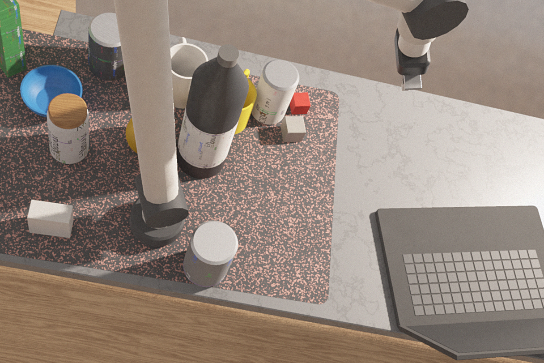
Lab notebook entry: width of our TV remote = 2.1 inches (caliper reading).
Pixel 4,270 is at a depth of 81.3 inches.
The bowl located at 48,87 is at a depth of 53.4 inches.
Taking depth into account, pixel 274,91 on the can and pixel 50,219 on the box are 17.1 inches apart.
